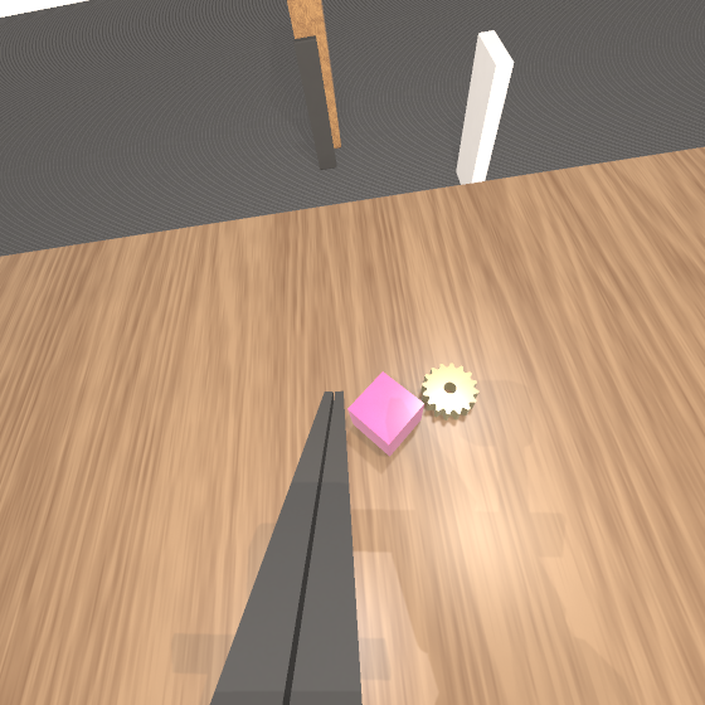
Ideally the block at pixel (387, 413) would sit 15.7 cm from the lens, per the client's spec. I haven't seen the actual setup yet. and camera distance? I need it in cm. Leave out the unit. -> 25.1
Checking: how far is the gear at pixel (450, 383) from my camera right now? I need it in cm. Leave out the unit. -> 28.3
